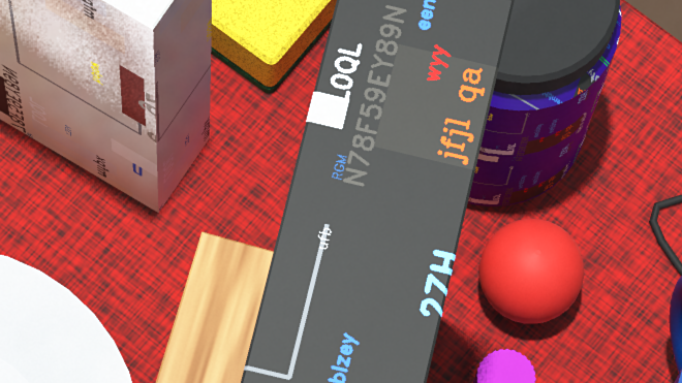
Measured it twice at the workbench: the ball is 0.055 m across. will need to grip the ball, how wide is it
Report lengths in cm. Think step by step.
True span = 5.5 cm (your figure)
So the width is 5.5 cm.
